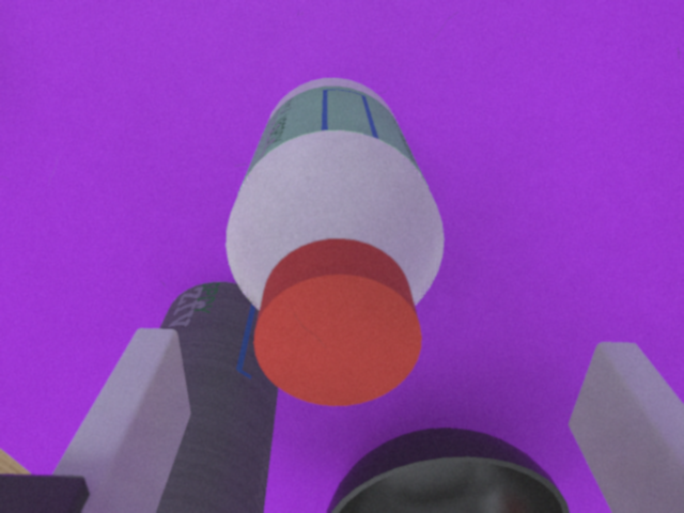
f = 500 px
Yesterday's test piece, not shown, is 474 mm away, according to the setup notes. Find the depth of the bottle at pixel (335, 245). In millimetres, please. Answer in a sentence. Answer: Along the camera's viewing axis, the bottle at pixel (335, 245) is 91mm out.
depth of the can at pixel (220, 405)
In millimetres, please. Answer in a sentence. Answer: The distance from the camera to the can at pixel (220, 405) is 155mm.
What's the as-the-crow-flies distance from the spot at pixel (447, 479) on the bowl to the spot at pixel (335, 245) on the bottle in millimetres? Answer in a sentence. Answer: Taking depth into account, the spot at pixel (447, 479) on the bowl and the spot at pixel (335, 245) on the bottle are 236mm apart.
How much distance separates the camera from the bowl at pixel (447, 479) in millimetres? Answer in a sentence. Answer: The camera is separated from the bowl at pixel (447, 479) by 280mm.
